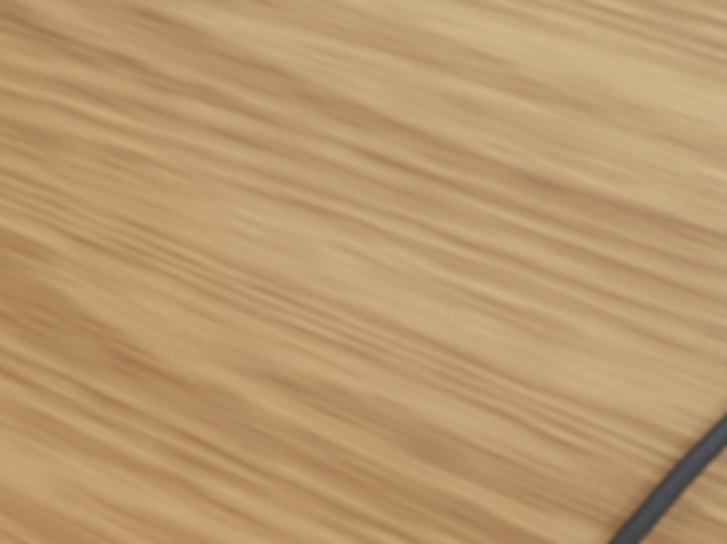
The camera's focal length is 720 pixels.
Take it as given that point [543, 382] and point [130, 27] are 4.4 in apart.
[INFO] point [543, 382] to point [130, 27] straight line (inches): 4.4
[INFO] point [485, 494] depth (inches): 4.7
